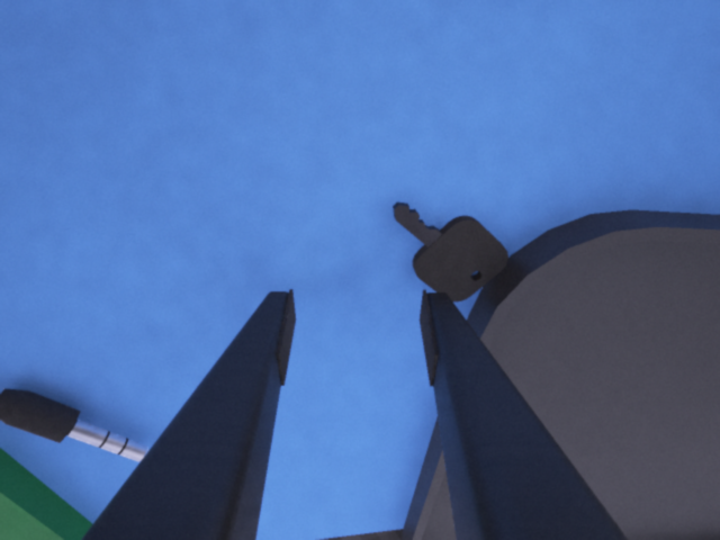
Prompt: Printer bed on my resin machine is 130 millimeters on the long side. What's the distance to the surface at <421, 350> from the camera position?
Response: 169 millimeters

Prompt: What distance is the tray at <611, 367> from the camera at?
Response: 184 millimeters

